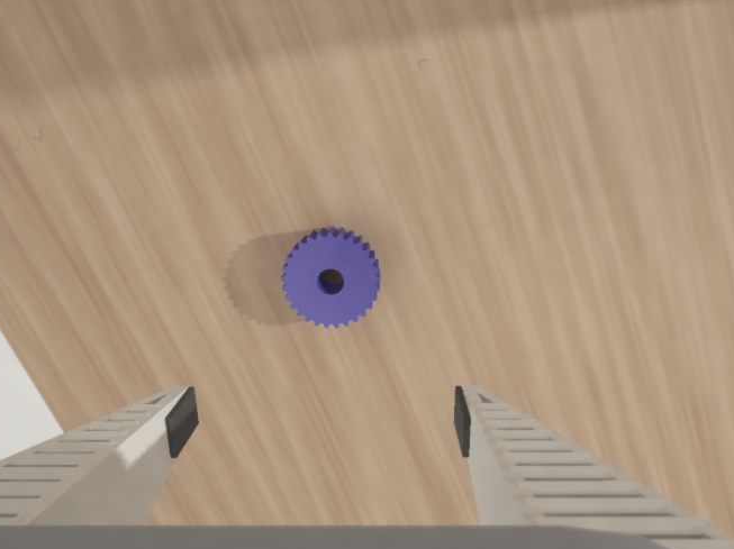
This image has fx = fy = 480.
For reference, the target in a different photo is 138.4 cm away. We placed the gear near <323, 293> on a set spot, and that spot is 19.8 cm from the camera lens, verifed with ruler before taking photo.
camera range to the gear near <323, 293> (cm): 19.8
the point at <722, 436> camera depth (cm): 23
